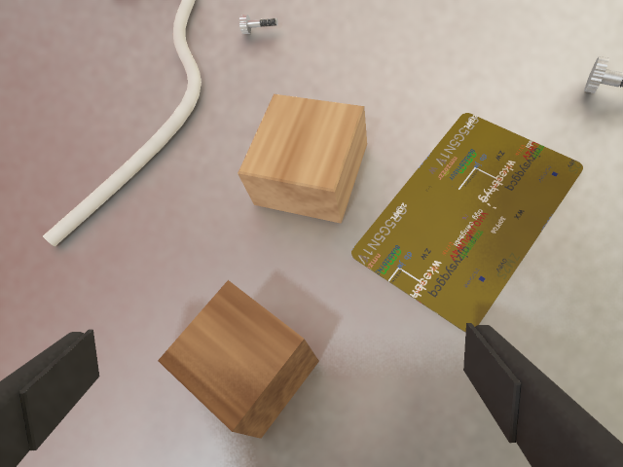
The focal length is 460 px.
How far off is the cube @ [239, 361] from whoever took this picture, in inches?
5.3 inches
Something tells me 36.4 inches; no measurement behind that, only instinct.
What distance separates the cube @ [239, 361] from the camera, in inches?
5.3 inches
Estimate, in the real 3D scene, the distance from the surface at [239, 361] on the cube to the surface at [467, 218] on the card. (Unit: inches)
4.1 inches
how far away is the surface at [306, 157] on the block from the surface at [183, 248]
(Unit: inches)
2.6 inches
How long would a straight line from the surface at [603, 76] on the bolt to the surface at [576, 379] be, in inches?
4.8 inches
